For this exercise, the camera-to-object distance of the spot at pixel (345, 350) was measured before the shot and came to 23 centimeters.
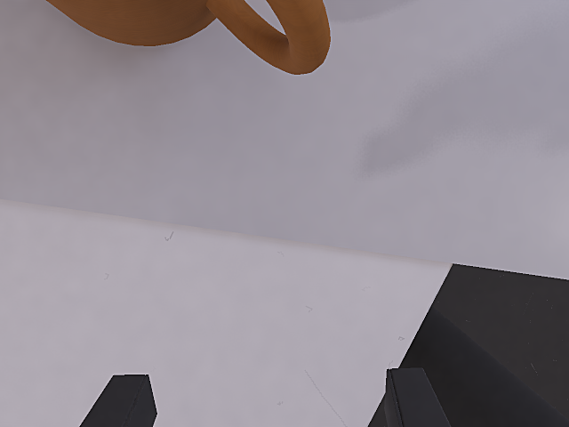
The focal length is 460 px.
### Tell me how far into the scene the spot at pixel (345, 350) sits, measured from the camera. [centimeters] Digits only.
23

